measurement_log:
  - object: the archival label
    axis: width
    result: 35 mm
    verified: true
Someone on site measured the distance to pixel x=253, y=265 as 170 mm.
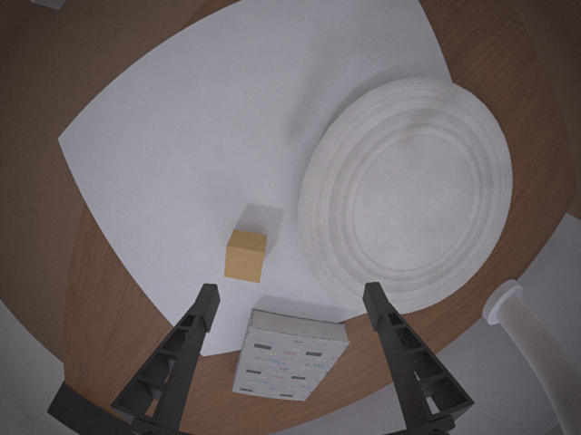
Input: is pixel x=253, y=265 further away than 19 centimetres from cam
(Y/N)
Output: N.
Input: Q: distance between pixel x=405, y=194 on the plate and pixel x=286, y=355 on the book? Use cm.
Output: 19
